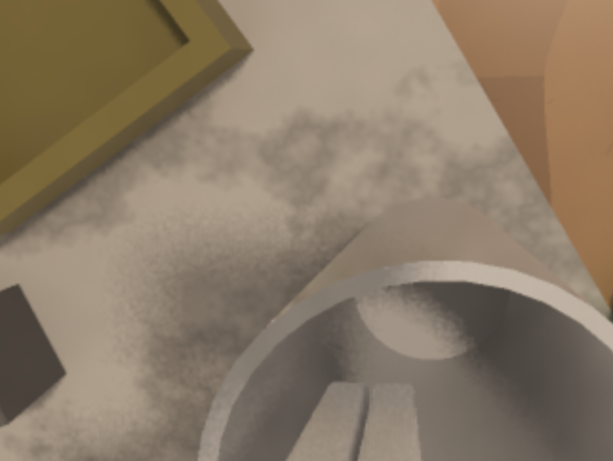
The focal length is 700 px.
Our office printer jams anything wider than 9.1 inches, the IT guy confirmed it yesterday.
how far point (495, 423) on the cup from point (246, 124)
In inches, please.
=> 4.3 inches.
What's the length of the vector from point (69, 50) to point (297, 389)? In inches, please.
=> 4.8 inches.
